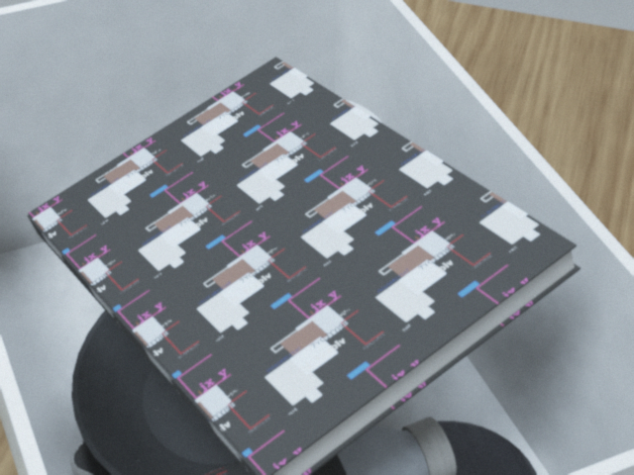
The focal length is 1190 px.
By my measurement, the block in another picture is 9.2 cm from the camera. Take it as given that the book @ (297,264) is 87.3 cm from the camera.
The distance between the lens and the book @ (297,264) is 87.3 cm.
